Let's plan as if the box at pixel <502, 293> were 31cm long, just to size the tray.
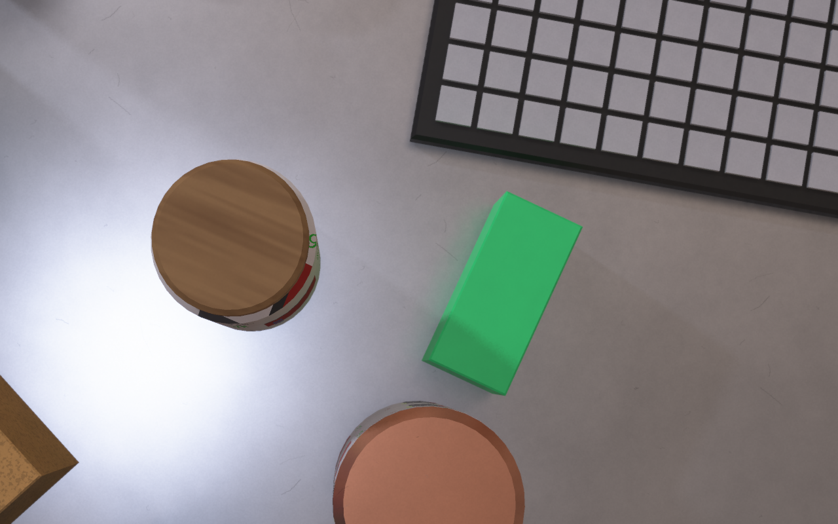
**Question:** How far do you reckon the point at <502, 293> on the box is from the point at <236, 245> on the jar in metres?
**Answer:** 0.138 metres

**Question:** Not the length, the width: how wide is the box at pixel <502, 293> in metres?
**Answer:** 0.038 metres

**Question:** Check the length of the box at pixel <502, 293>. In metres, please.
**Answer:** 0.079 metres

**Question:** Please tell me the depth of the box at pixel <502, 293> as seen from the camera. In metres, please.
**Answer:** 0.662 metres

